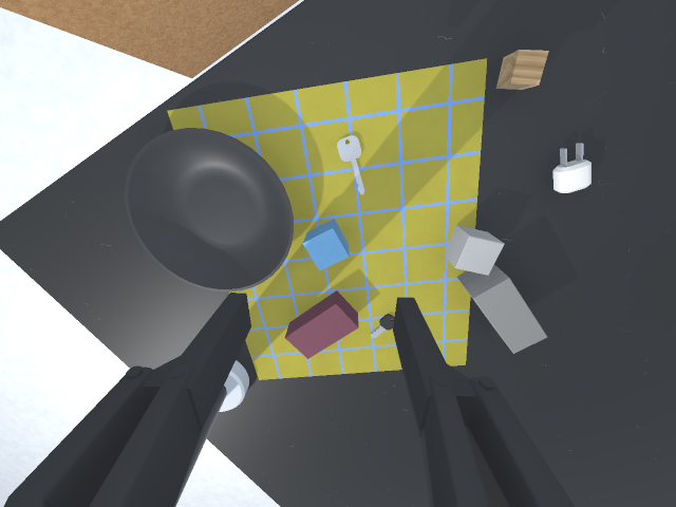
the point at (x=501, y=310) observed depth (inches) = 10.2
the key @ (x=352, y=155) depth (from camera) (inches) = 9.7
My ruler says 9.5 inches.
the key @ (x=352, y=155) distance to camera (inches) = 9.5
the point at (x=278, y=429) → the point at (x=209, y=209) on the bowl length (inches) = 13.2
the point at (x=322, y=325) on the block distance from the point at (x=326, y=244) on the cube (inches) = 3.8
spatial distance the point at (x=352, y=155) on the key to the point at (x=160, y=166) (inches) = 6.7
